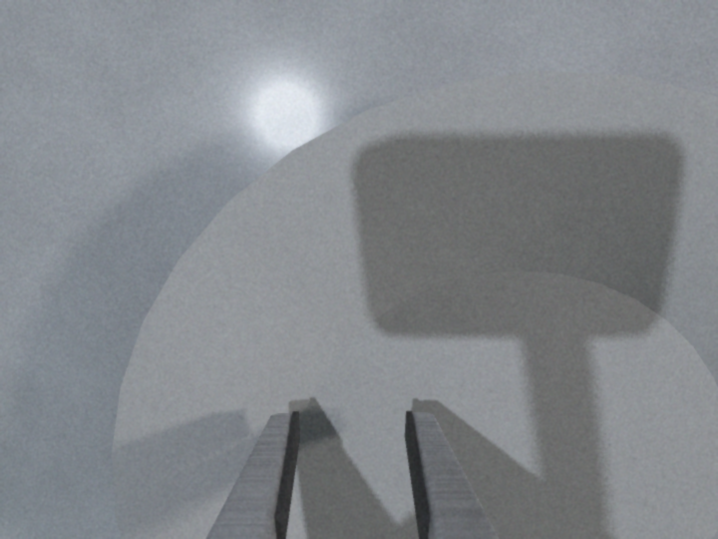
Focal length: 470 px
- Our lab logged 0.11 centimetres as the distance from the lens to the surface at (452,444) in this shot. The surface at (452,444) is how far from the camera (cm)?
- 0.11 centimetres can't be right. It looks like about 13.2 centimetres.
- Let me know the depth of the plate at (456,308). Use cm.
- 12.4 centimetres.
